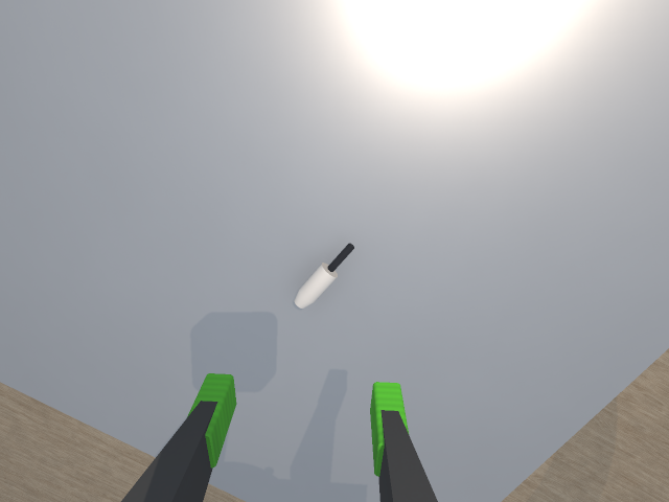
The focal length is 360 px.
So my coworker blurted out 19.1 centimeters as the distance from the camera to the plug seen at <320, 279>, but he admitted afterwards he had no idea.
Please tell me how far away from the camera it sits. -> 18.5 centimeters
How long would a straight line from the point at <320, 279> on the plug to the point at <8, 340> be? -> 20.3 centimeters
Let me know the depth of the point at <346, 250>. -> 18.3 centimeters
